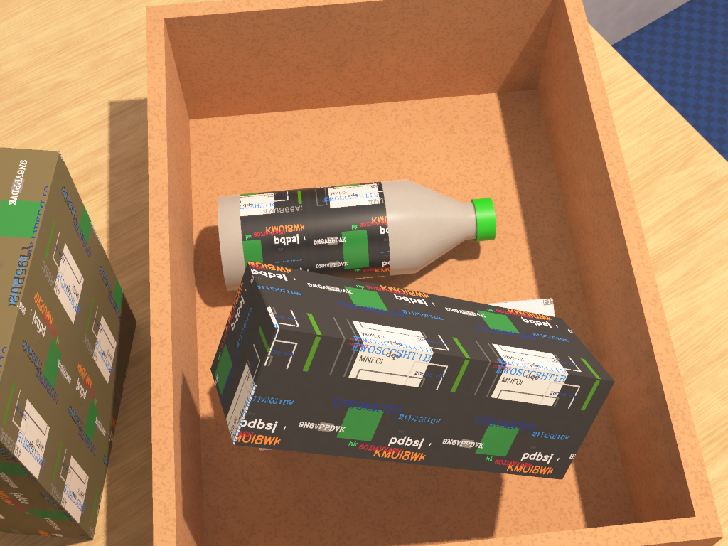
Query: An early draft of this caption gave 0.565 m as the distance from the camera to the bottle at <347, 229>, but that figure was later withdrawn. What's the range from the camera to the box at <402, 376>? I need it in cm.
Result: 52.3 cm.
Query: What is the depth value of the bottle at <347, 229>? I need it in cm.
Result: 71 cm.
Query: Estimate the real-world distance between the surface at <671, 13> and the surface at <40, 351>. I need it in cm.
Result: 177.5 cm.
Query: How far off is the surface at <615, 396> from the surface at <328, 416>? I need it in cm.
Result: 25.6 cm.
